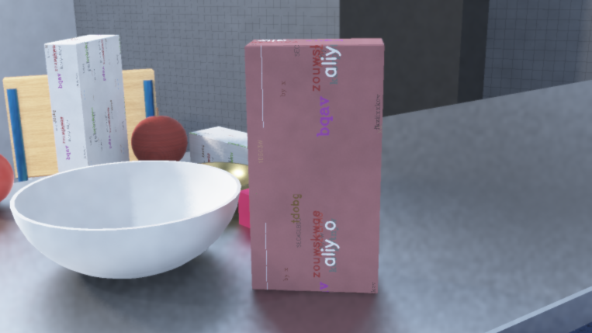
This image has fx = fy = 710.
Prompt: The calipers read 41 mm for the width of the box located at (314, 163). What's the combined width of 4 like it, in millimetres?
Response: 164 millimeters

